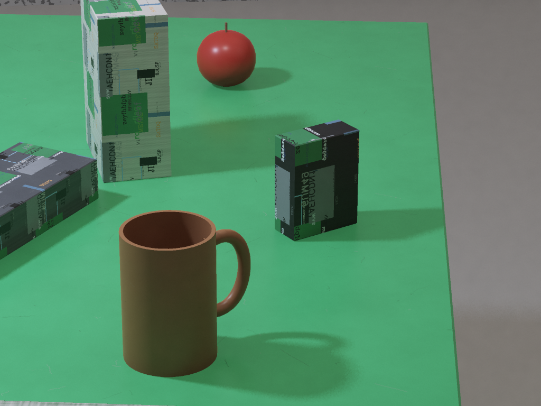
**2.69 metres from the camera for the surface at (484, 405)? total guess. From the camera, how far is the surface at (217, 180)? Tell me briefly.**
Roughly 1.59 metres from the viewpoint.

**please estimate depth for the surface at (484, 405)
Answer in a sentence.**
The depth is 2.51 metres.

